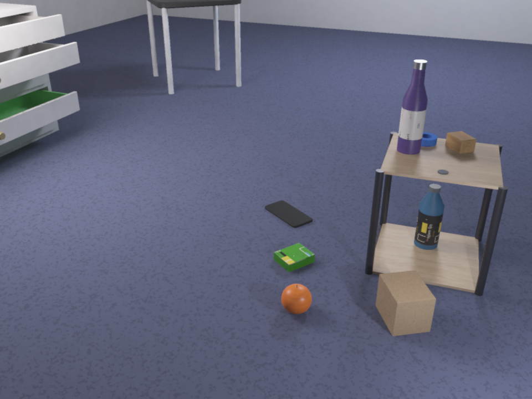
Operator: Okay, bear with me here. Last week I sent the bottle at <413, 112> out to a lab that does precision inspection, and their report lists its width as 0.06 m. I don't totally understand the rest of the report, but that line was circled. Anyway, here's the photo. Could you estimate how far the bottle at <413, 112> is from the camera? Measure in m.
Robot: 1.386 m
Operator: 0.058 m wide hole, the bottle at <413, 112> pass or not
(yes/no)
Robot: no
